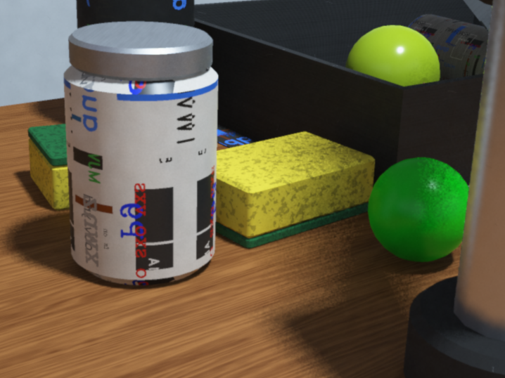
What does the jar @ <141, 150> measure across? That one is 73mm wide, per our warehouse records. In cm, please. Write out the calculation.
Actual size ≈ 7.3 cm (given)
So the width is 7.3 cm.
